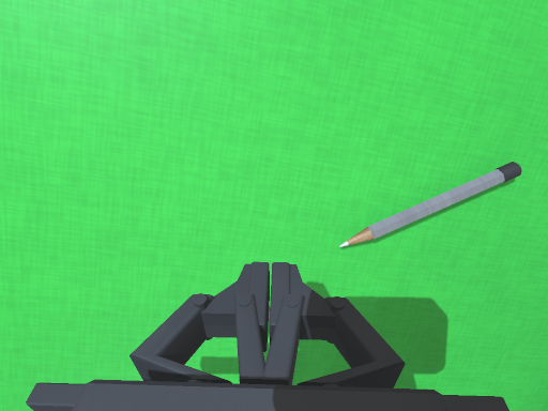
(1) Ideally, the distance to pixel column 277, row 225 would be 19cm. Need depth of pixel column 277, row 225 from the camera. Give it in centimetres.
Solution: About 17.3cm.
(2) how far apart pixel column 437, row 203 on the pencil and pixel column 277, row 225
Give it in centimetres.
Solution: About 8.3cm.
